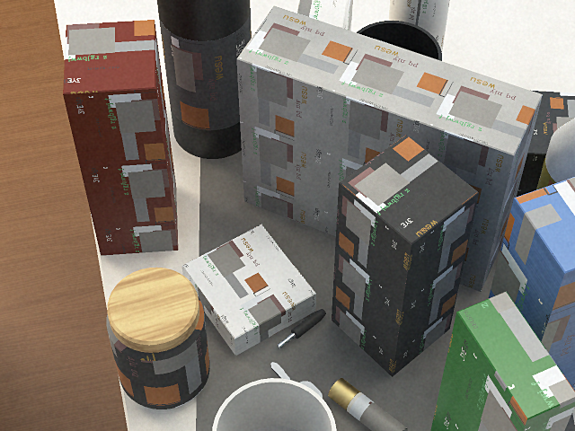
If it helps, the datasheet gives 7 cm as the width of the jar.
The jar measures 7 cm across.
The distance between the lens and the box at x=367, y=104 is 85 cm.
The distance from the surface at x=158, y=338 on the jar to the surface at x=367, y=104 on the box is 23 cm.
